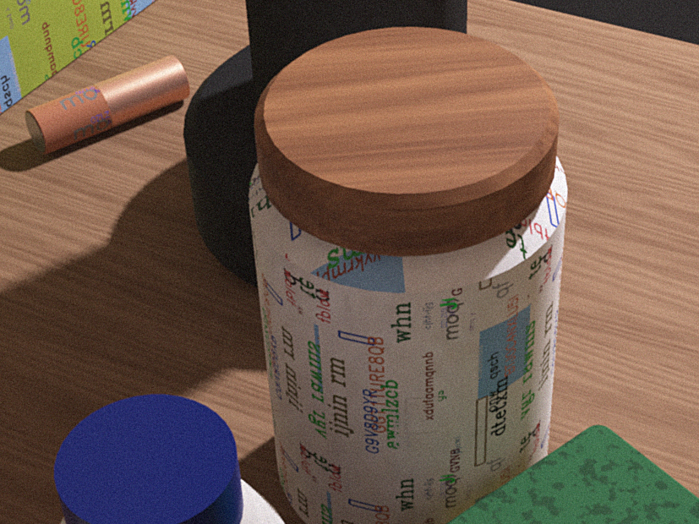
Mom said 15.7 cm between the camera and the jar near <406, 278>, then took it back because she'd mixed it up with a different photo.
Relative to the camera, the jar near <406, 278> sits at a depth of 28.1 cm.
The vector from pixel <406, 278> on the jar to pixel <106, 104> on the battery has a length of 20.6 cm.
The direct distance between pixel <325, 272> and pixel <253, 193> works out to 2.9 cm.
